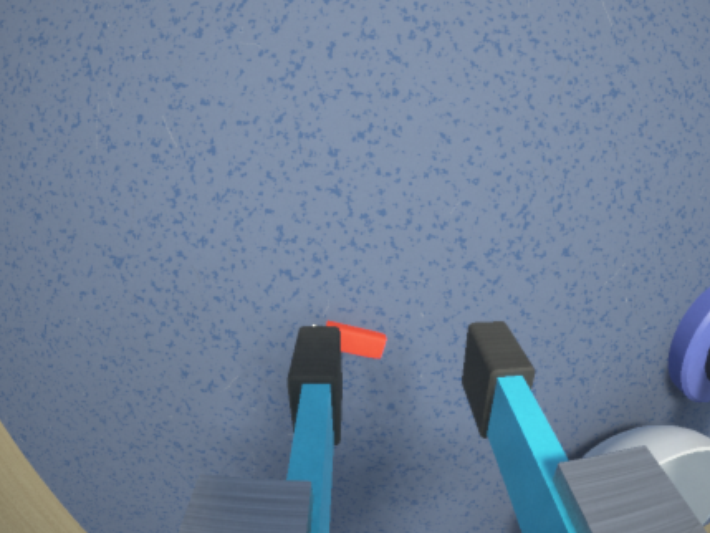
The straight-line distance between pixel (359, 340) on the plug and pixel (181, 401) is 12.5cm.
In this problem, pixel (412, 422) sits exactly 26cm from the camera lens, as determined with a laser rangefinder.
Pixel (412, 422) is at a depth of 26cm.
